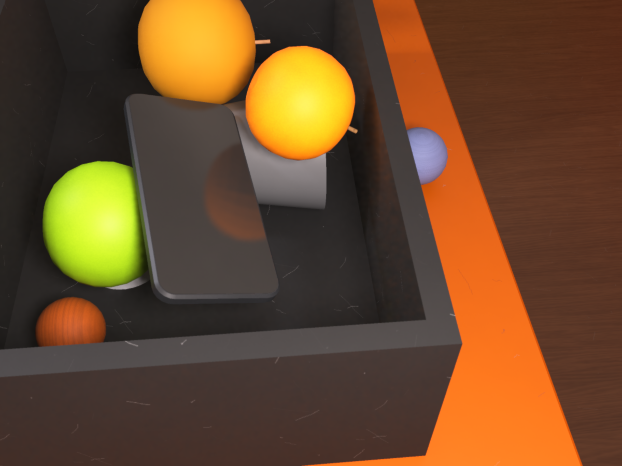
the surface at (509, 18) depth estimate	80.9 in
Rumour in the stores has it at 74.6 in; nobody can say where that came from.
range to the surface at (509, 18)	80.9 in
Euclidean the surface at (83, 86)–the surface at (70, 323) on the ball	10.8 in
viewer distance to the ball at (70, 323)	15.5 in
